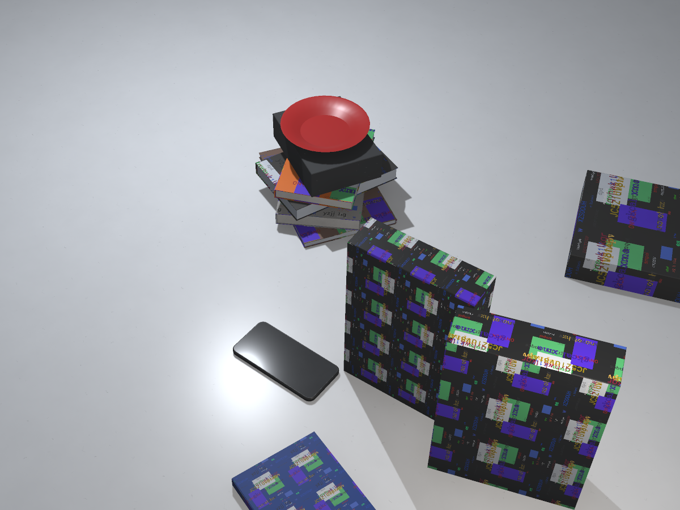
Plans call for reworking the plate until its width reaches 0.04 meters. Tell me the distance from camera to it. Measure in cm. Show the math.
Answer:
Real size ≈ 14.2 cm
Endpoints: (280, 124), (369, 124)
Size in the image = 369 − 280 = 89 px
Focal length ≈ 980 px
Distance from the camera = focal length × real size / size in the image = 980 × 14.2 / 89 = 156.4 cm
